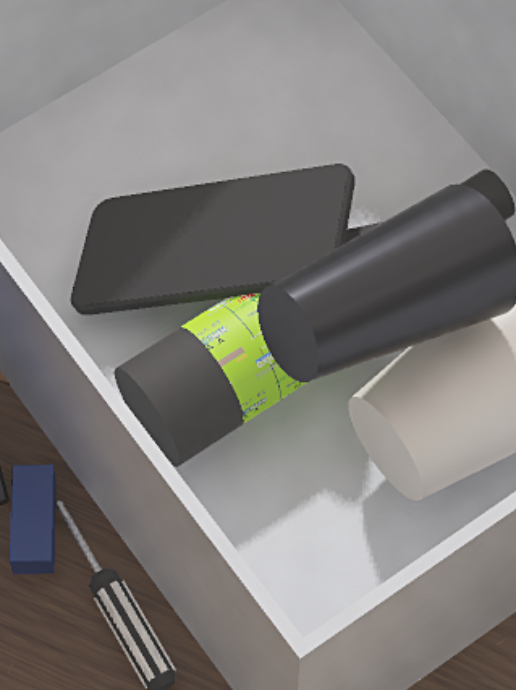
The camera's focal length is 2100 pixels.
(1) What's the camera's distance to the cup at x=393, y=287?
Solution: 98.2 cm
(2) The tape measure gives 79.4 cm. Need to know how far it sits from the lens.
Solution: 79.4 cm
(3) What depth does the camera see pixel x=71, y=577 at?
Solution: 87.1 cm
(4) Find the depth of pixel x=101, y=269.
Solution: 91.7 cm
